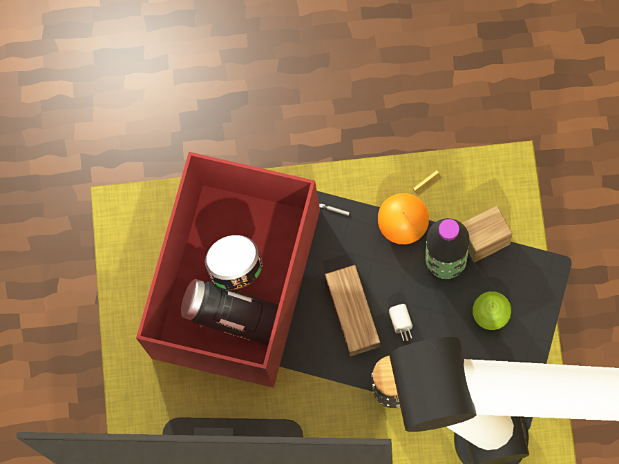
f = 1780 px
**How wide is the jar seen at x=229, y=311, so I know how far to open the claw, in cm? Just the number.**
7

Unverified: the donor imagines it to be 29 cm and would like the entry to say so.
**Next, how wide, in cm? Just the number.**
7

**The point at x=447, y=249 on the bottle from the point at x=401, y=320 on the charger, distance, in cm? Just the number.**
17

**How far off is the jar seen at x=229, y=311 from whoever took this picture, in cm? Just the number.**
274

